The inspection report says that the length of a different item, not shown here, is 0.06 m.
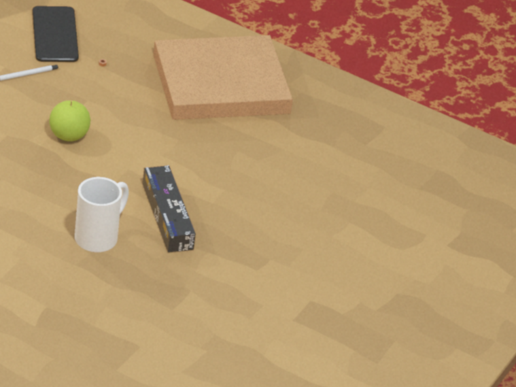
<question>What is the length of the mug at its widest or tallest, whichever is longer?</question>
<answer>approx. 0.12 m</answer>
